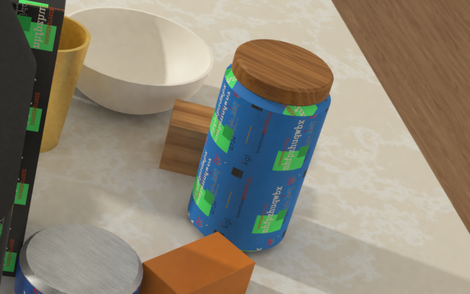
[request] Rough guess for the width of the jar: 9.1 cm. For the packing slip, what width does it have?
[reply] 8 cm
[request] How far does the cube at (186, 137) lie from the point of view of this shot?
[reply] 85.9 cm
